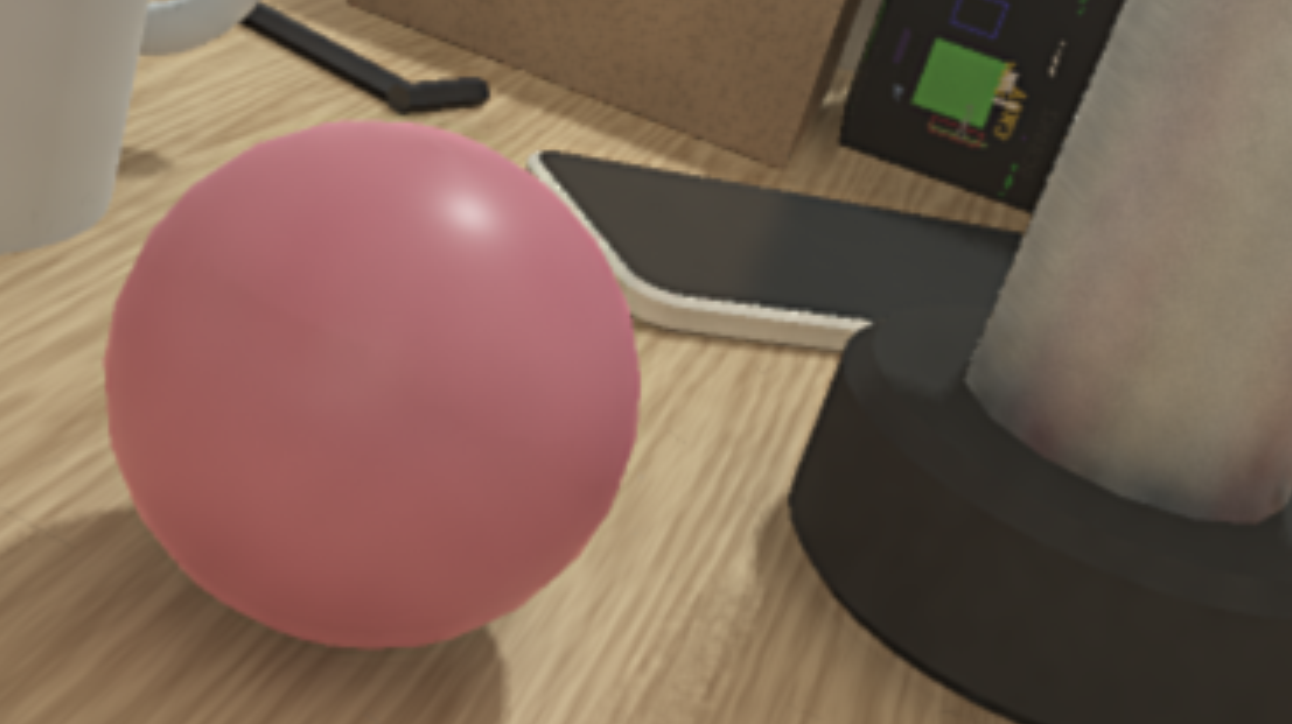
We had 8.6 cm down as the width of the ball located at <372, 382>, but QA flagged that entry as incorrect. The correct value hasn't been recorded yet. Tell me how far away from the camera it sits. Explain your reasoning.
Physical size ≈ 6.3 cm
Endpoints: (106, 382), (638, 382)
Apparent size = 638 − 106 = 532 px
Focal length ≈ 1840 px
Distance = focal length × physical size / apparent size = 1840 × 6.3 / 532 = 21.8 cm
